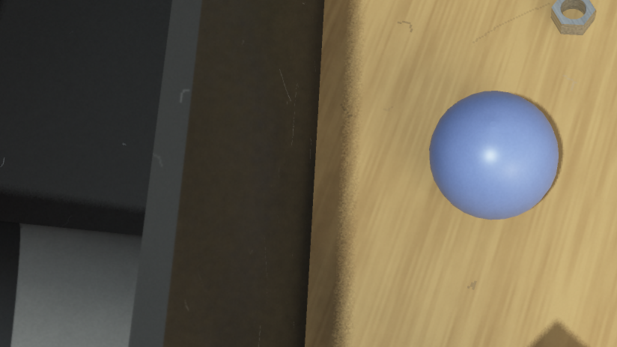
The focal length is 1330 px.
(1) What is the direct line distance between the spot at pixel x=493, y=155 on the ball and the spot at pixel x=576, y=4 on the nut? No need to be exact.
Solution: 9 cm
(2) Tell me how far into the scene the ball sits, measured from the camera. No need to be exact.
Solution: 39 cm
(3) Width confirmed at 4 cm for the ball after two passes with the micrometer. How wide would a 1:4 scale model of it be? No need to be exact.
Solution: 1 cm
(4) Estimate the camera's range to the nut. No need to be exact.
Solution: 47 cm
